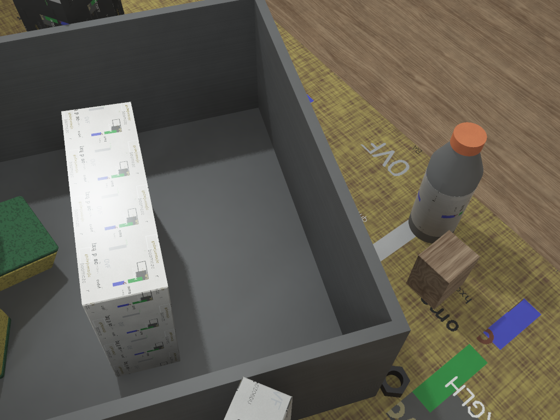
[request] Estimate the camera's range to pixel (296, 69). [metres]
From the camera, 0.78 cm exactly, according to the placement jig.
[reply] About 0.78m, going by the photo. Is 0.78 cm a typo?
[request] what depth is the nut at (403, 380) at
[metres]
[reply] 0.53m
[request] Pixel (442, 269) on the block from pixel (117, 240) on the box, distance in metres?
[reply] 0.302m
